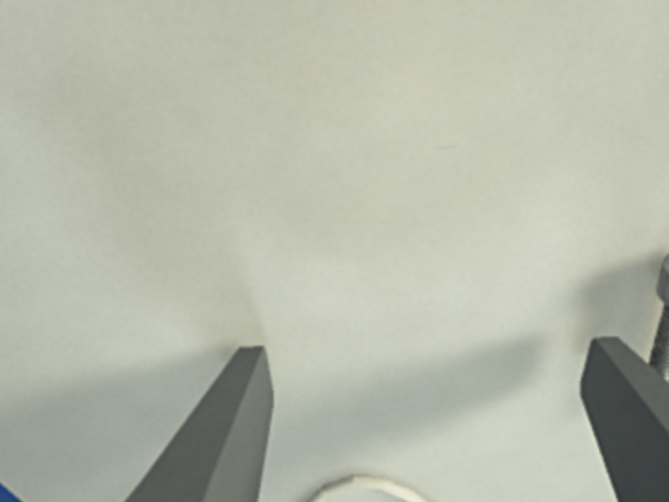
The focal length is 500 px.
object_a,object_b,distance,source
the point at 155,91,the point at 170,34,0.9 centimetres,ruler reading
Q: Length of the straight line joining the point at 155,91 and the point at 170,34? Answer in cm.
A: 0.9
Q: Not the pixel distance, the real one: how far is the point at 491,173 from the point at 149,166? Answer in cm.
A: 5.8
